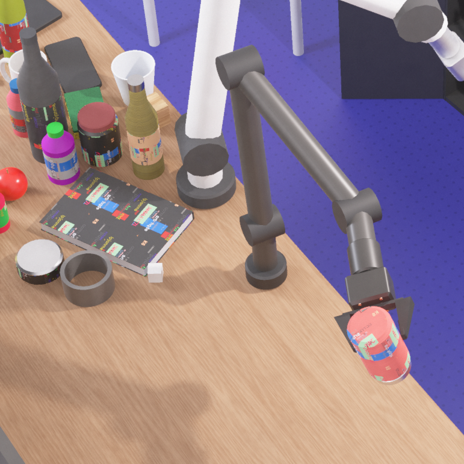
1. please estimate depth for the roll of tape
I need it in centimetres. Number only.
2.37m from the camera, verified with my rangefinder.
237
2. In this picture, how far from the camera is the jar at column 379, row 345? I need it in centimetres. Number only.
195
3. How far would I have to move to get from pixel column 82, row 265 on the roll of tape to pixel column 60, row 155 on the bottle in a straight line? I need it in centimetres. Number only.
17
